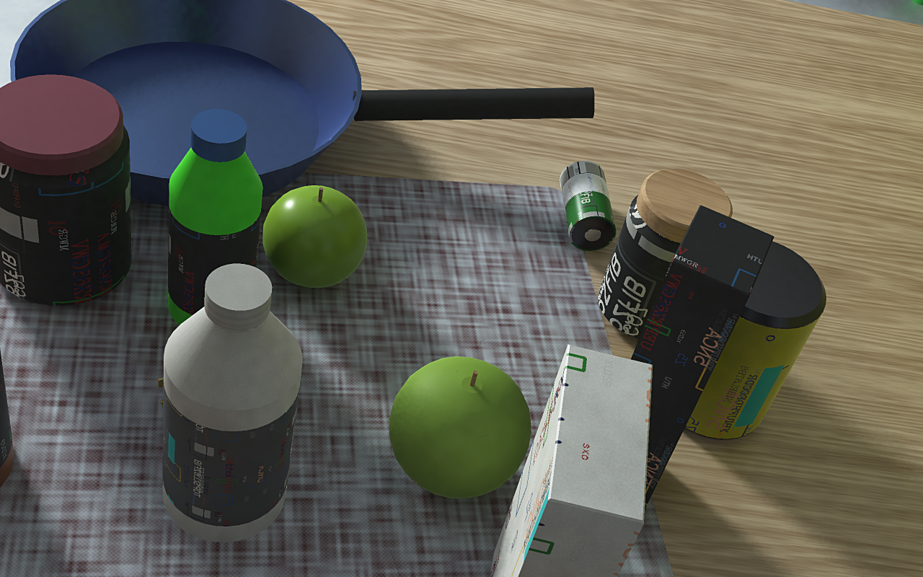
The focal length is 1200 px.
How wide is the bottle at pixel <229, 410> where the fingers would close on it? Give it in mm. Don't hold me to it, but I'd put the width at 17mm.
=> 63
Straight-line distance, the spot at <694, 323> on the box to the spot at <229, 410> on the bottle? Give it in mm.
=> 225
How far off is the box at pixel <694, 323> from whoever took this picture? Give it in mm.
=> 581
